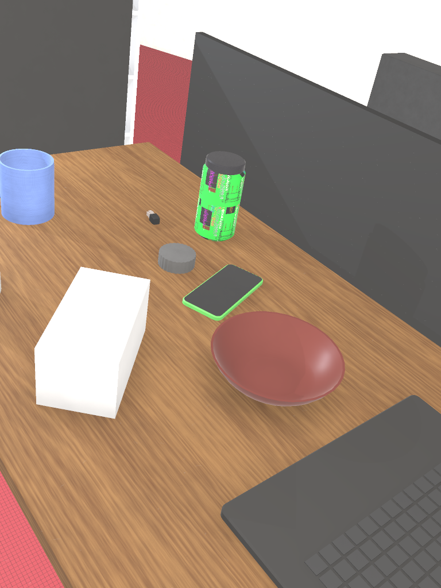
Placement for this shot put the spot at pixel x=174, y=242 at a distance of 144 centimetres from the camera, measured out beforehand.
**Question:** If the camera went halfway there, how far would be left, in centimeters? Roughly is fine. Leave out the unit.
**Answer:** 72

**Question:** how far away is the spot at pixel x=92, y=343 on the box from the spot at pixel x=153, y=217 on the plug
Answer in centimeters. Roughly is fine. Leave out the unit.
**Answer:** 62

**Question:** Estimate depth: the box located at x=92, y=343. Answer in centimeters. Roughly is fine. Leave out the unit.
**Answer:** 92

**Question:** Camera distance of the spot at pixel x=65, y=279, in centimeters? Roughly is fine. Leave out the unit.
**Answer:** 125

